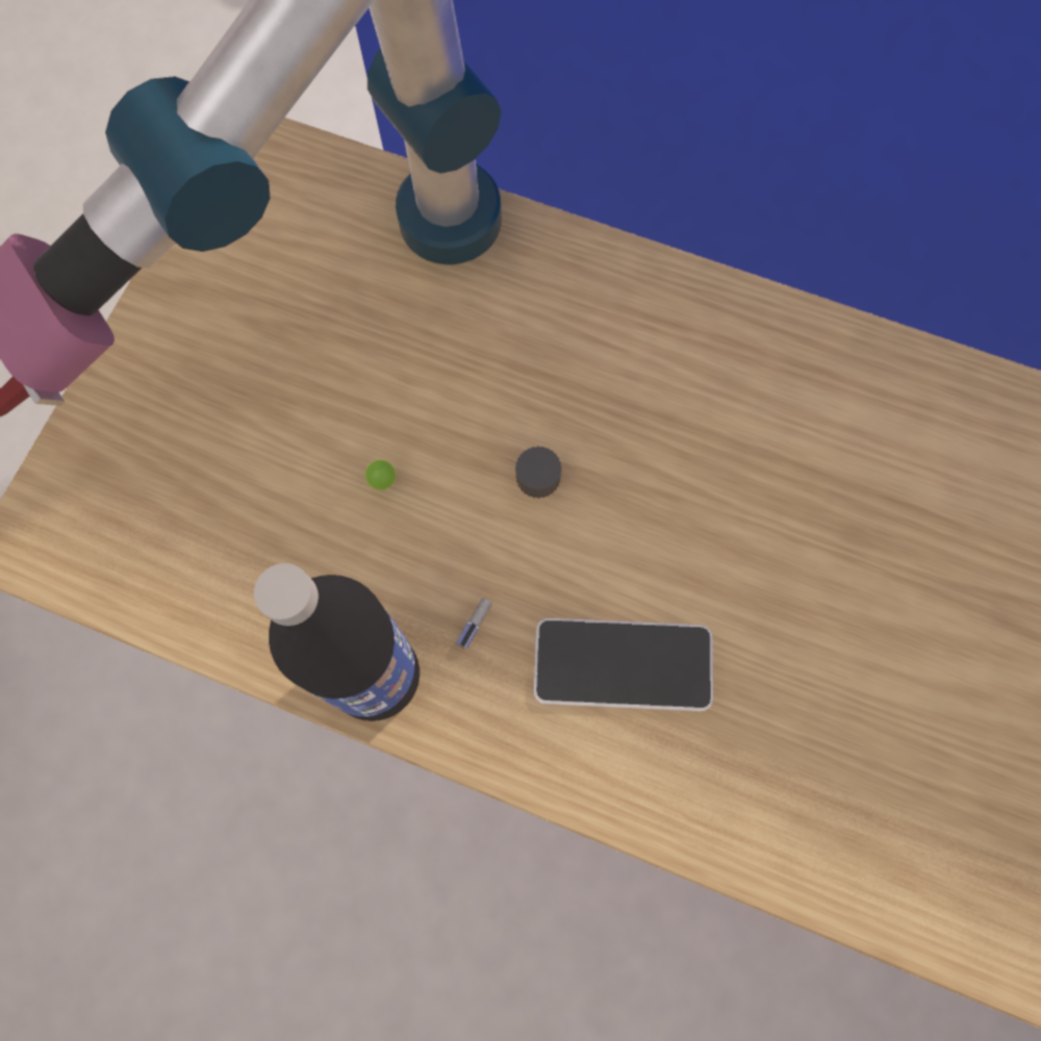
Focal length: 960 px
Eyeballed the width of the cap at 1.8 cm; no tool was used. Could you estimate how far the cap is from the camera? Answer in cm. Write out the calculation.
Physical span ≈ 3.8 cm
Opposite edges: (515, 472), (560, 472)
Span in the image = 560 - 515 = 45 px
Distance from the camera = focal length × physical span / span in the image = 960 × 3.8 / 45 = 81.1 cm
